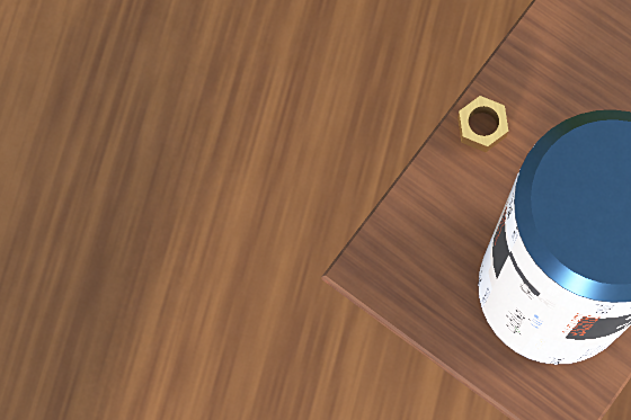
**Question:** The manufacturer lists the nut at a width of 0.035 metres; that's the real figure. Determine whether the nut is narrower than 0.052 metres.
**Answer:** Yes

